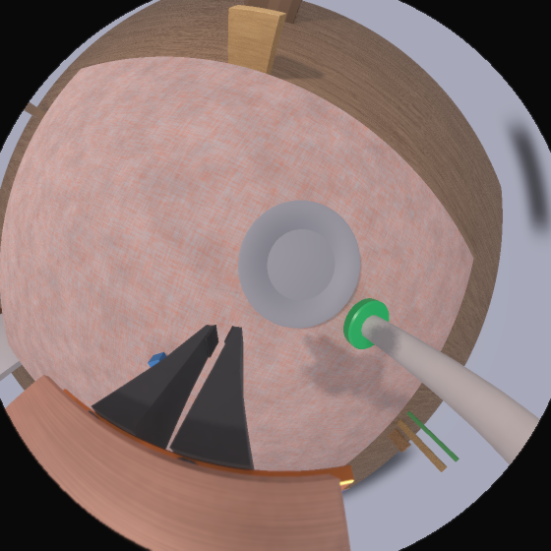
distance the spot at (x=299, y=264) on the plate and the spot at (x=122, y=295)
27.7 cm.
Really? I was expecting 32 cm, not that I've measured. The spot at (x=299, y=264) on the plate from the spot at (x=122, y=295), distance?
27.7 cm.
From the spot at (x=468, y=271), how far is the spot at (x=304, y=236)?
57.5 cm.
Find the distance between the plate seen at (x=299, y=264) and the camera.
25.8 cm.
